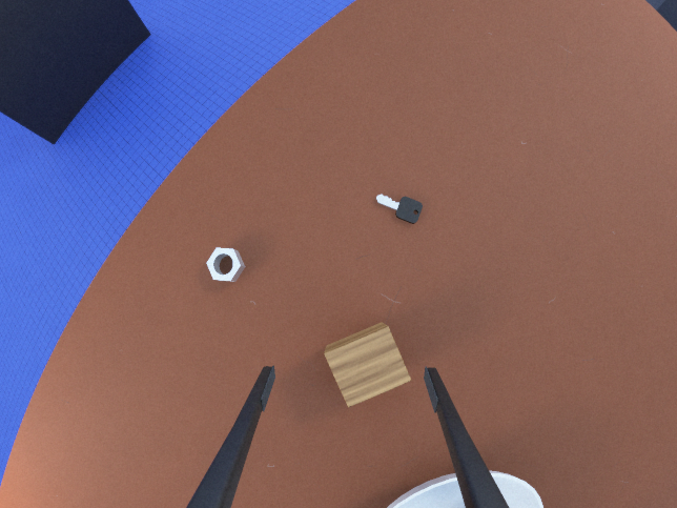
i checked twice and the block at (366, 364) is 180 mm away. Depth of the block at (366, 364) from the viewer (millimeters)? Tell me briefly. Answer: 180 mm from the camera.
